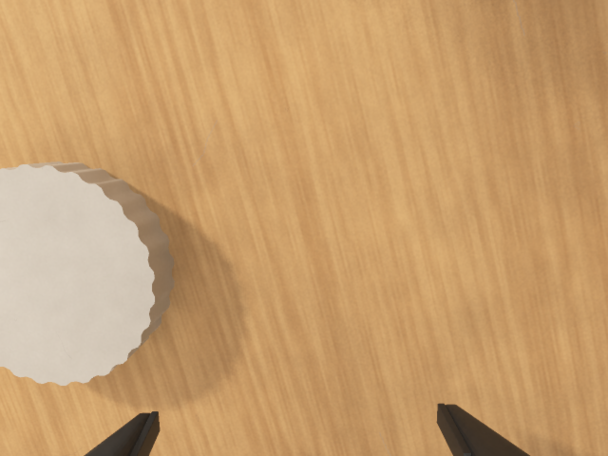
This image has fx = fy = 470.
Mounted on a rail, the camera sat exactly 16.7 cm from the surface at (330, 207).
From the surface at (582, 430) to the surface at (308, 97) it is 15.6 cm.
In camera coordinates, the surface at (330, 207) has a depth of 16.7 cm.
